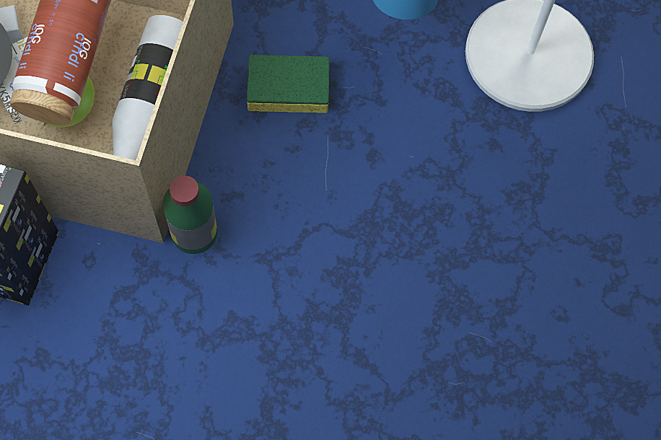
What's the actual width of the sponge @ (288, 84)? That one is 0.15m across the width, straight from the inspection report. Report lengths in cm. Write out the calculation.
Real span ≈ 15.0 cm (as stated)
No estimate is needed, so the answer is 15.0 cm.
